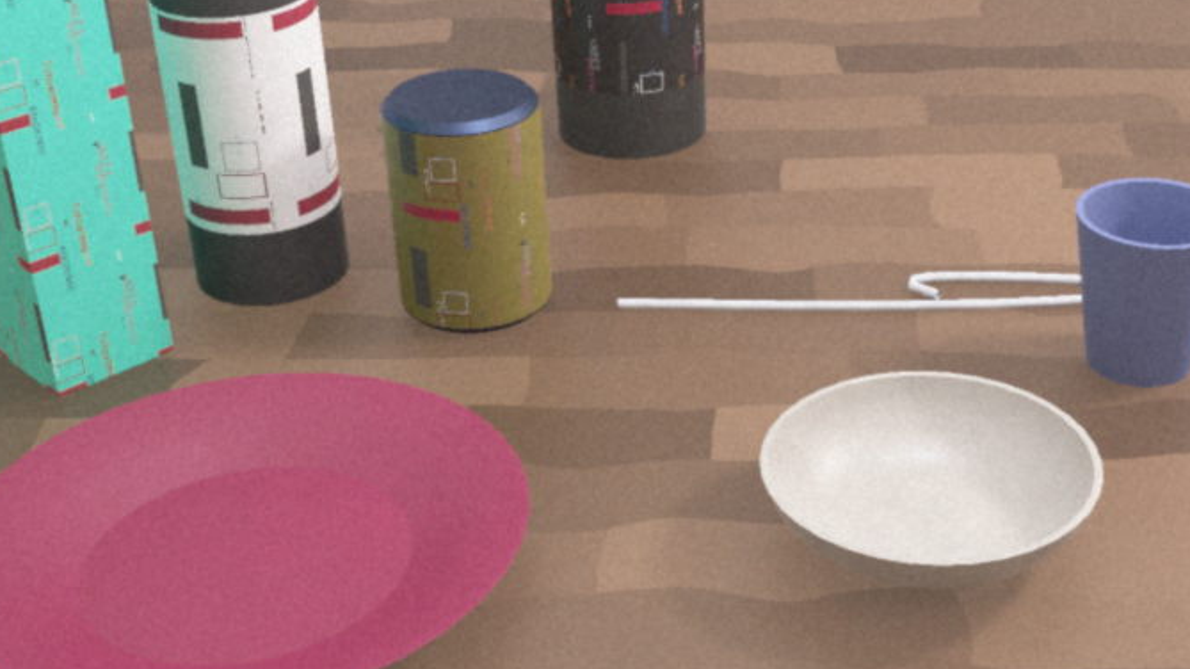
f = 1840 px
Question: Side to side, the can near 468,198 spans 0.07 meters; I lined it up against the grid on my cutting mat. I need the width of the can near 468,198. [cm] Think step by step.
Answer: Actual span = 7.0 cm, as given
There's nothing to calculate: the width is 7.0 cm.
